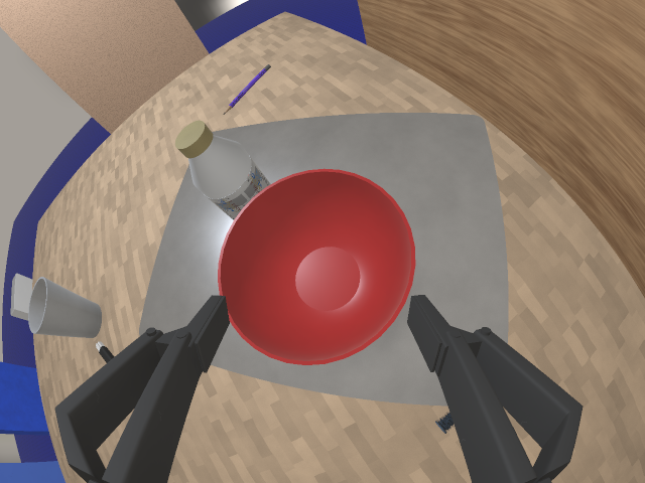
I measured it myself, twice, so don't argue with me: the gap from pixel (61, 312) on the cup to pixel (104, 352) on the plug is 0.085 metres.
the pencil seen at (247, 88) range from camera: 0.438 metres.
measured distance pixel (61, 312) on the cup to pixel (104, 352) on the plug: 0.085 metres.
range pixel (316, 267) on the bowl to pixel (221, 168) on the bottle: 0.132 metres.
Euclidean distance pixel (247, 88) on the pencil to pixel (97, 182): 0.405 metres.
